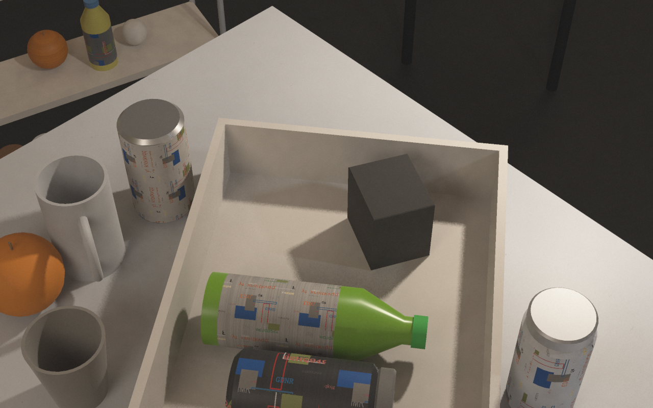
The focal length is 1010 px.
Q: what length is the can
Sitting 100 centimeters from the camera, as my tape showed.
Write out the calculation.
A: Distance ≈ 100.0 cm (from the question)
Edge pixels: (145, 99), (171, 222)
Span in the image = √((171 − 145)² + (222 − 99)²) = 126 px
Real span = distance × span in the image / focal length = 100.0 × 126 / 1010 = 12.5 cm
